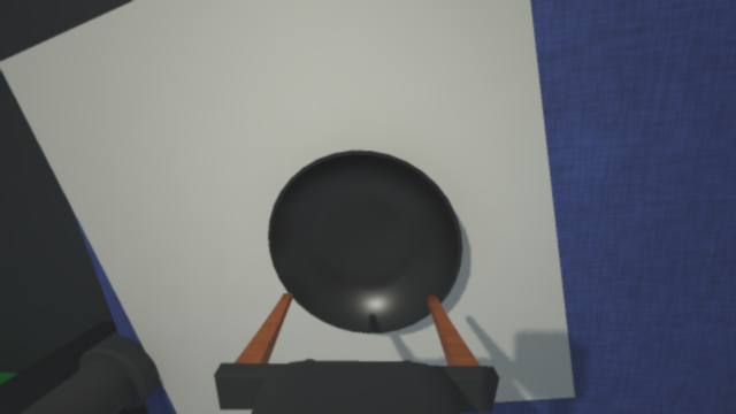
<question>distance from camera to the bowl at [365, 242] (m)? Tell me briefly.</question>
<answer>0.249 metres.</answer>
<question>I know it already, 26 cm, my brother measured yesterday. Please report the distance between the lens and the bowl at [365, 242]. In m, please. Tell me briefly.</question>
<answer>Depth: 0.26 metres.</answer>
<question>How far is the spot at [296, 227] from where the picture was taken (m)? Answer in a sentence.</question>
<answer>It's 0.254 metres away.</answer>
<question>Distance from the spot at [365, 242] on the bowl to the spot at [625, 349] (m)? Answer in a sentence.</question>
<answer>It comes to 0.264 metres.</answer>
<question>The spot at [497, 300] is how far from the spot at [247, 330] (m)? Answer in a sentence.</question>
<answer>It comes to 0.271 metres.</answer>
